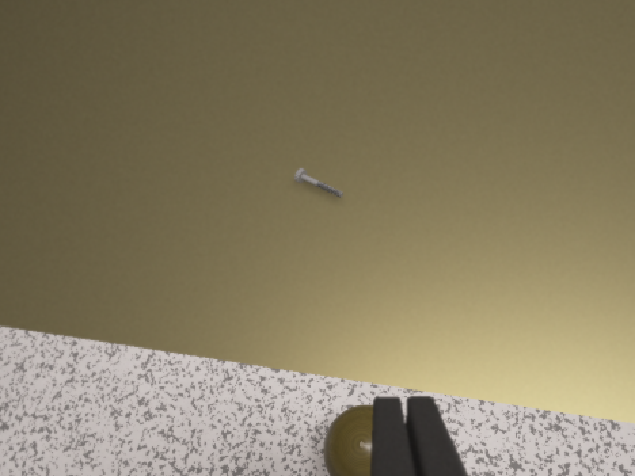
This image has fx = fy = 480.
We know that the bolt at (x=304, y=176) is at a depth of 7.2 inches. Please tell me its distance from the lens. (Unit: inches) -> According to the information above, 7.2 inches.
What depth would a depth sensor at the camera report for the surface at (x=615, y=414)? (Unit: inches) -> 5 inches from the camera.
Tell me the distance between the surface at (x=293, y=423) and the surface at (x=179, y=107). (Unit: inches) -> 5.7 inches
